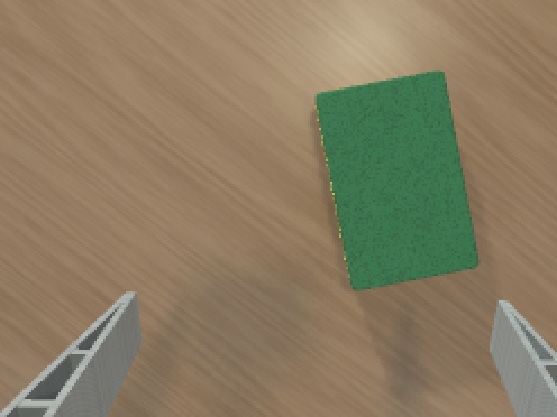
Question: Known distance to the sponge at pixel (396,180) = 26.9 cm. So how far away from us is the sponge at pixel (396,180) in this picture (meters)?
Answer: 0.269 meters

